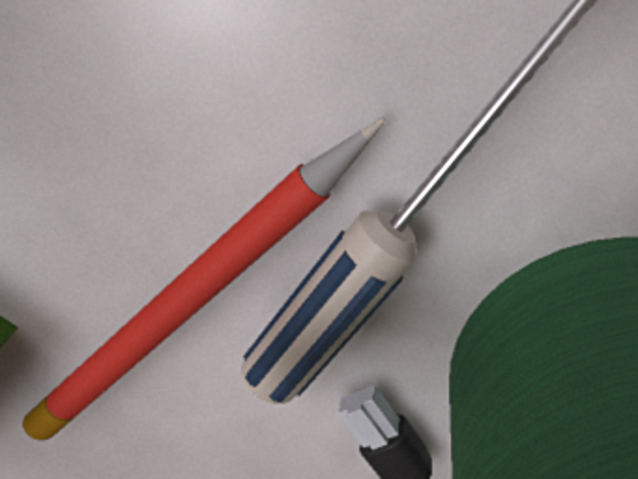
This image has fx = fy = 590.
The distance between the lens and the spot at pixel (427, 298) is 154mm.
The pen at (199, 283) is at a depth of 152mm.
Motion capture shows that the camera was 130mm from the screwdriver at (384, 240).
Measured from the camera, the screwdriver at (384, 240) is 130mm away.
